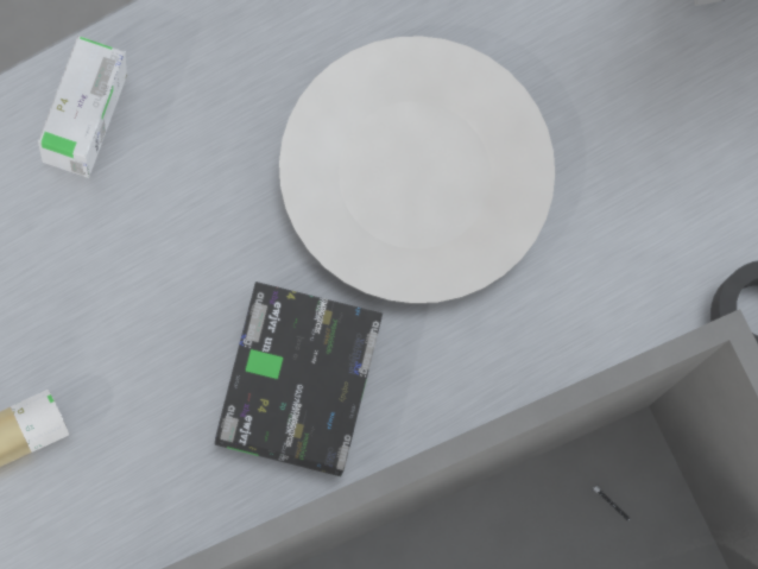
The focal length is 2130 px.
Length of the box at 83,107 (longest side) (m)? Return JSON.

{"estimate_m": 0.067}

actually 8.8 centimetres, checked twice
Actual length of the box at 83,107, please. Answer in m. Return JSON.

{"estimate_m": 0.088}

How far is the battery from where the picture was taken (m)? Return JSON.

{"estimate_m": 1.423}

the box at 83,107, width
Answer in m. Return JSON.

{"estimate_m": 0.041}

